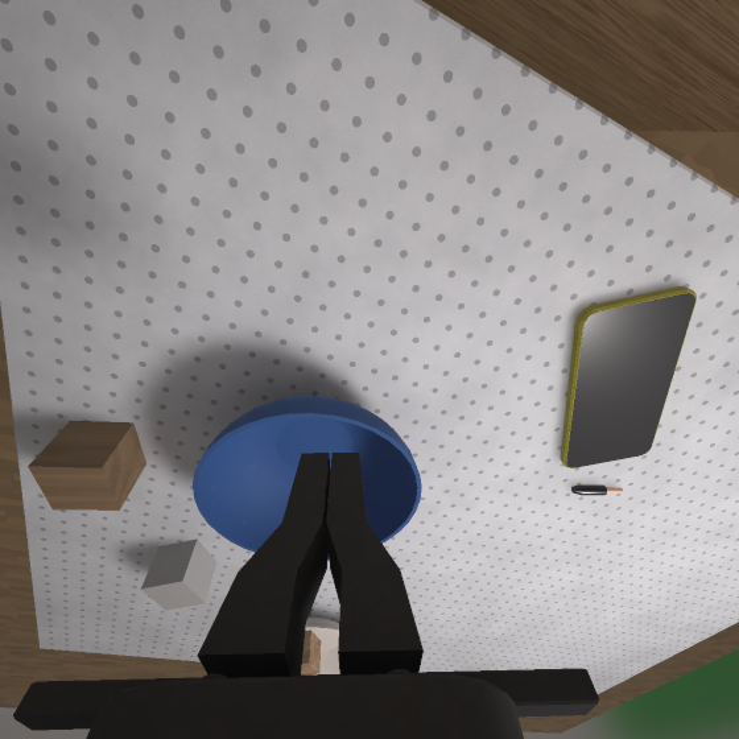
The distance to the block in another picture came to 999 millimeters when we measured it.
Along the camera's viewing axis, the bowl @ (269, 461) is 292 millimeters out.
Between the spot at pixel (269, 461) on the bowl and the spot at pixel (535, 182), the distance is 258 millimeters.
